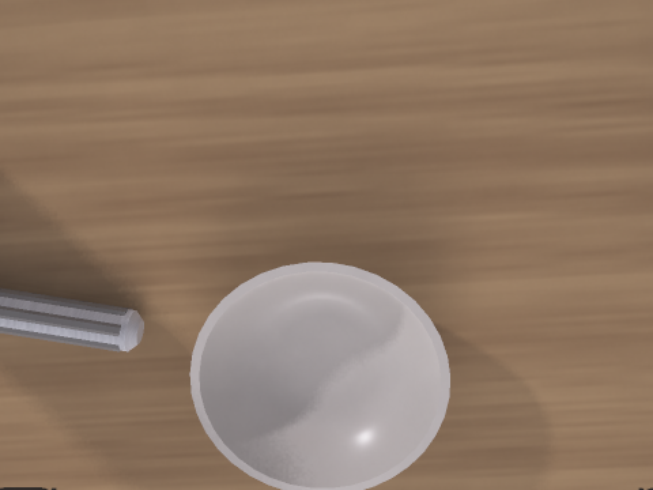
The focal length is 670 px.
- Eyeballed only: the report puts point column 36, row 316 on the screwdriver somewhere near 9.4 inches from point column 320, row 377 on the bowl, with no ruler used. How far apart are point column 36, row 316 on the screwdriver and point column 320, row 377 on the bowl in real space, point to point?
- 3.9 inches
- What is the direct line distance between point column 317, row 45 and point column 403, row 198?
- 2.2 inches
